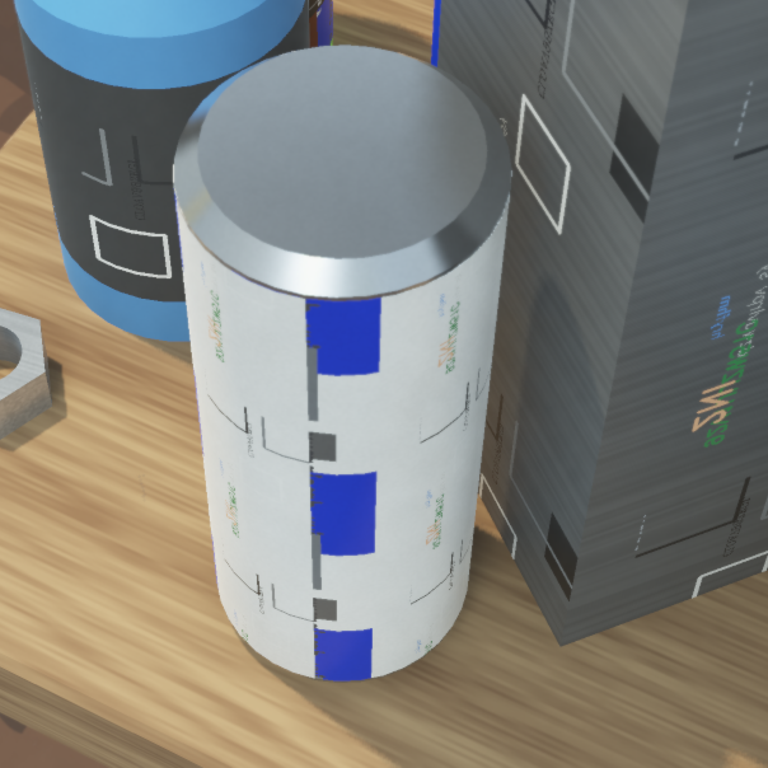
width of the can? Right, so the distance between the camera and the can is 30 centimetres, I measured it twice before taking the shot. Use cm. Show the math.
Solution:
Depth ≈ 30.0 cm (given)
Endpoints: (193, 363), (491, 363)
Size in pixels = 491 - 193 = 298 px
Focal length ≈ 1880 px
True size = depth × size in pixels / focal length = 30.0 × 298 / 1880 = 4.8 cm
